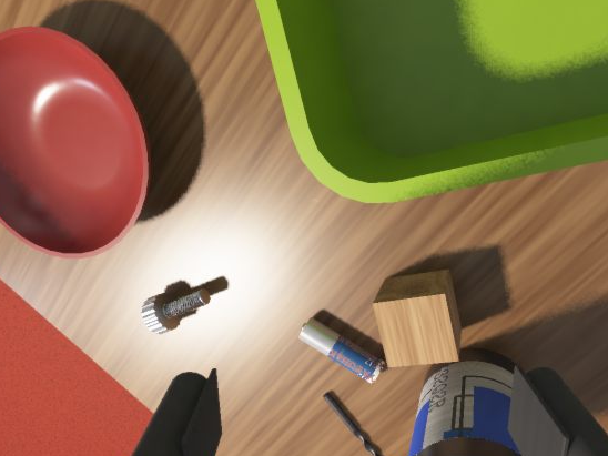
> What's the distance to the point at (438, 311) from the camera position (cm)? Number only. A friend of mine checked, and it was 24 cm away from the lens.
24
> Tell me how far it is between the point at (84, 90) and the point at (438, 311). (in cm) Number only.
23.8
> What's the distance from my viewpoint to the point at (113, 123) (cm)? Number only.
31
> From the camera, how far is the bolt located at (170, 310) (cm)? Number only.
31.6
